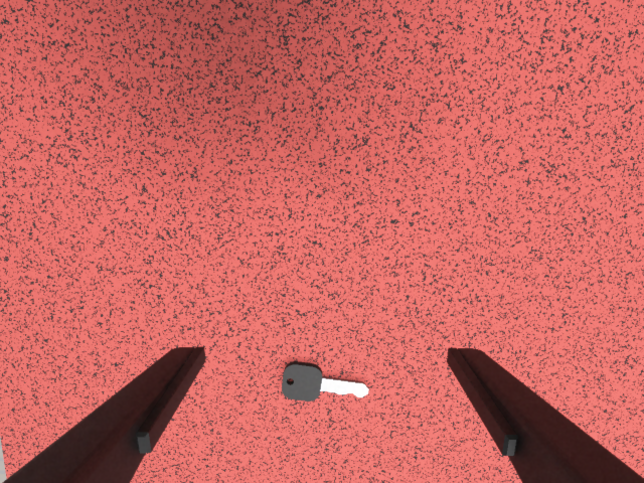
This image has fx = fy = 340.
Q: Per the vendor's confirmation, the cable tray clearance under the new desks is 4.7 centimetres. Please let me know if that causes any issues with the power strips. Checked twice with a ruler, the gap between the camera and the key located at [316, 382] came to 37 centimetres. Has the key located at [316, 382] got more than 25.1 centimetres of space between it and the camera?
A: yes
